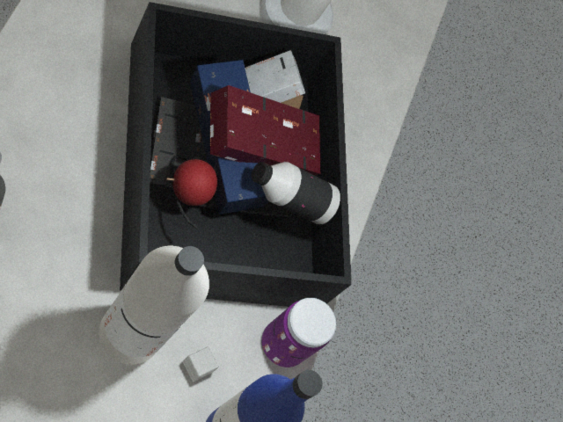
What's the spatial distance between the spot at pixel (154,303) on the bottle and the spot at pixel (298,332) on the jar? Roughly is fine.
Roughly 26 cm in a straight line.

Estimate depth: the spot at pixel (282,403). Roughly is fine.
The camera is 124 cm from the spot at pixel (282,403).

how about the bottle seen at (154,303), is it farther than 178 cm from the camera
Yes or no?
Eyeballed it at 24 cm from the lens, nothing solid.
no

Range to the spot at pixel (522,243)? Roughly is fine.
It's roughly 259 cm from the lens.

